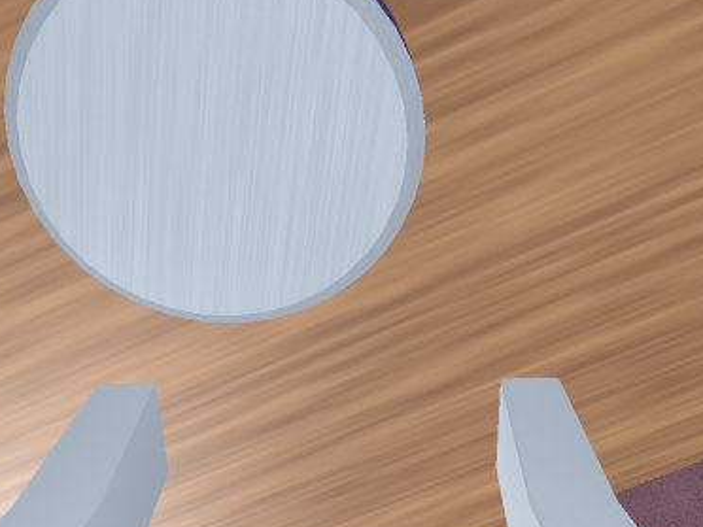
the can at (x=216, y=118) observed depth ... 16.2 cm.
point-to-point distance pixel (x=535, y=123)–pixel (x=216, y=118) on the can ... 8.1 cm.
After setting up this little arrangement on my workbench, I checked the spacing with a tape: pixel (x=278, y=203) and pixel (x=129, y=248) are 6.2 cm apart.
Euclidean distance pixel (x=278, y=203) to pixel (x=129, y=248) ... 6.2 cm.
